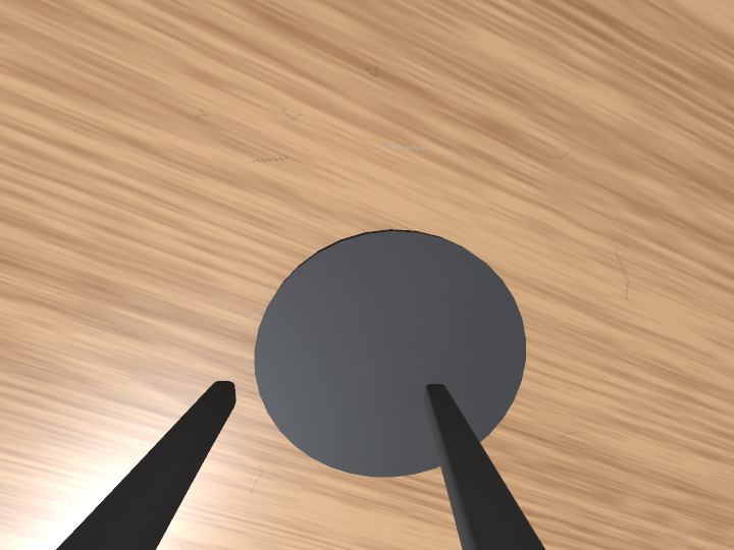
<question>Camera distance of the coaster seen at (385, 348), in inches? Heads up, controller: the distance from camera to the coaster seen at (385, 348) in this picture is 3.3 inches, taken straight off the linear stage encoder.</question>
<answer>3.3 inches.</answer>
